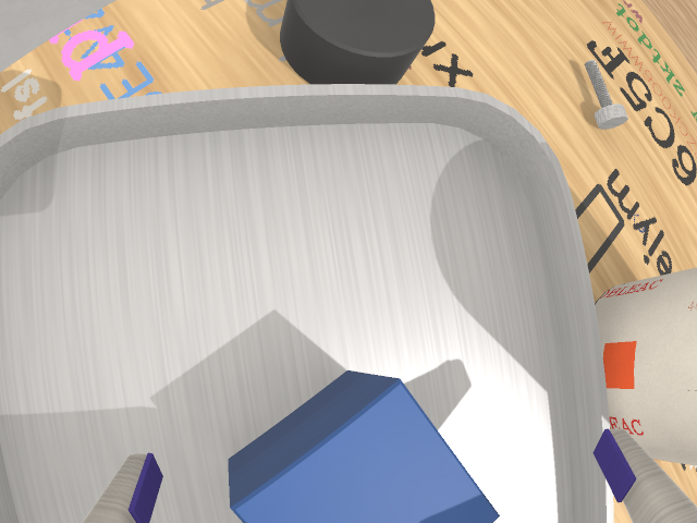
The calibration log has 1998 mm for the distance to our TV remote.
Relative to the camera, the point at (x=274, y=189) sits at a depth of 129 mm.
